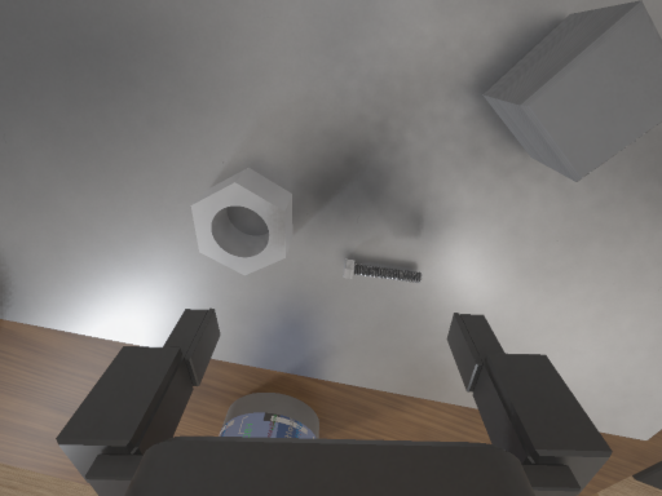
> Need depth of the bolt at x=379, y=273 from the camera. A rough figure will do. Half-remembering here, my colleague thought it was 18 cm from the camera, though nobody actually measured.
The distance from the camera to the bolt at x=379, y=273 is 16 cm.
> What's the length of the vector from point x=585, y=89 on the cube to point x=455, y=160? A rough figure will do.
Going straight from point x=585, y=89 on the cube to point x=455, y=160 covers 5 cm.
